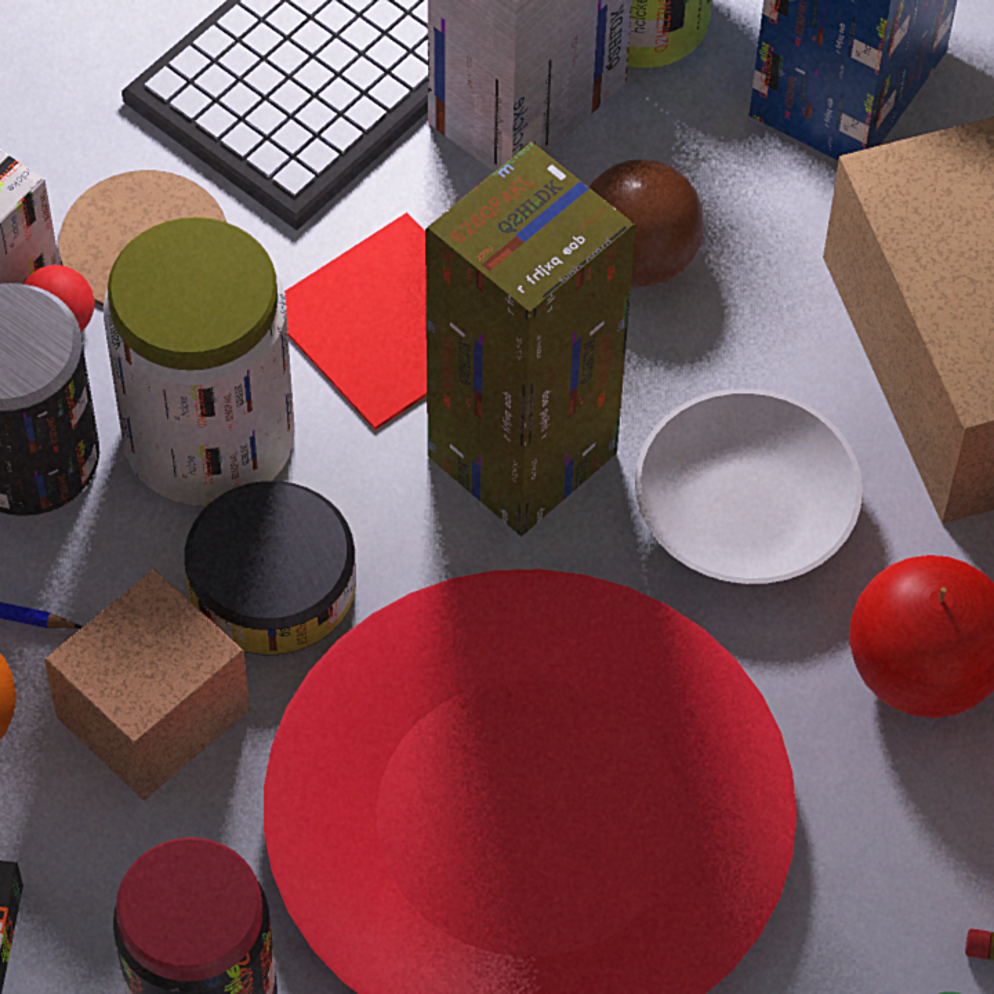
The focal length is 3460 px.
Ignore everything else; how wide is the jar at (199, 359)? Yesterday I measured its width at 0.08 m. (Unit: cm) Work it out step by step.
Real size: about 8.0 cm (from the question)
So the width is 8.0 cm.
